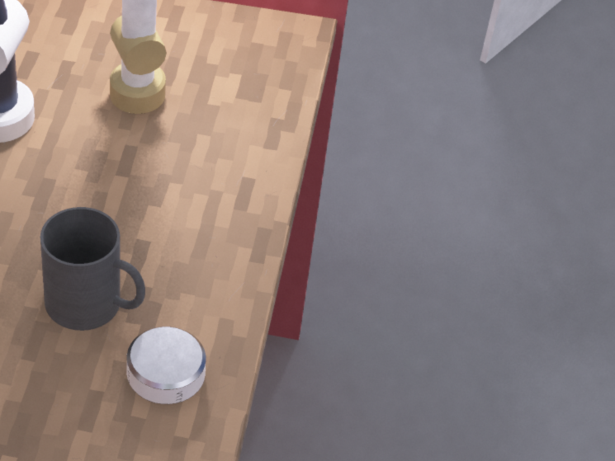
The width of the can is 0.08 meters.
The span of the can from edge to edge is 0.08 meters.
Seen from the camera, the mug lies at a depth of 1.52 meters.
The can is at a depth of 1.5 meters.
